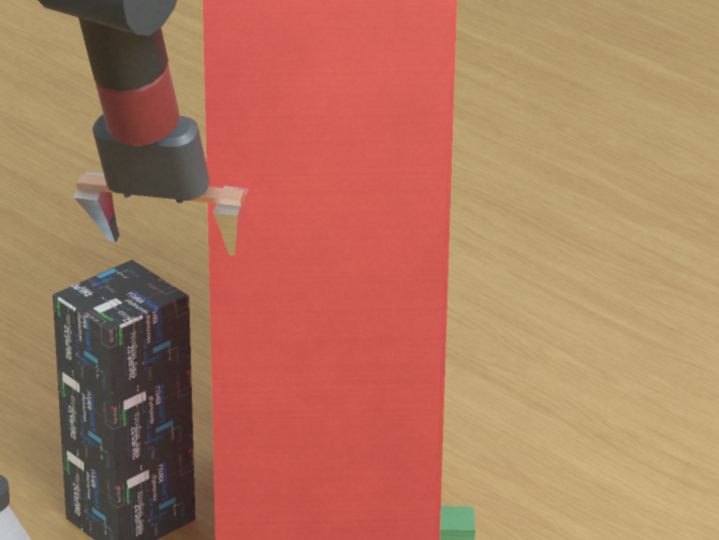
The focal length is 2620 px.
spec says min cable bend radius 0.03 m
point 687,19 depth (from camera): 2.7 m
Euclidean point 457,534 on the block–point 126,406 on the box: 0.26 m
